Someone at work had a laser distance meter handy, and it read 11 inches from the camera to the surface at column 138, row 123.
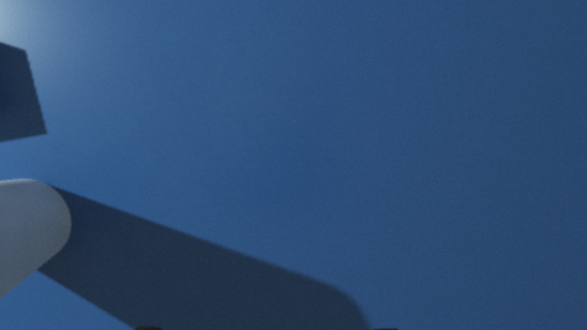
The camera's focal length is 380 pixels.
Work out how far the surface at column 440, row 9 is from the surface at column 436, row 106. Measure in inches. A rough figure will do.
about 3 inches
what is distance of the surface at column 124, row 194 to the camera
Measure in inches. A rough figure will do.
about 11 inches
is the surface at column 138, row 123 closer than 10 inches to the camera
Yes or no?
no
